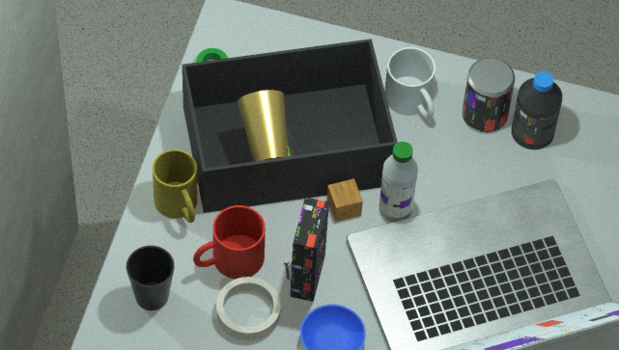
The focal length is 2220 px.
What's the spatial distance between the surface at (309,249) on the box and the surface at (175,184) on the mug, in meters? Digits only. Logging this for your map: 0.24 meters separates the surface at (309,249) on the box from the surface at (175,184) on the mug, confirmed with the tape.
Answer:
0.24
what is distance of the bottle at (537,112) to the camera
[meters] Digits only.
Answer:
2.55
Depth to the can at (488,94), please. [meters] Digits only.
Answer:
2.56
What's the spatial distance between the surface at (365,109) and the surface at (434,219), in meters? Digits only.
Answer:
0.17
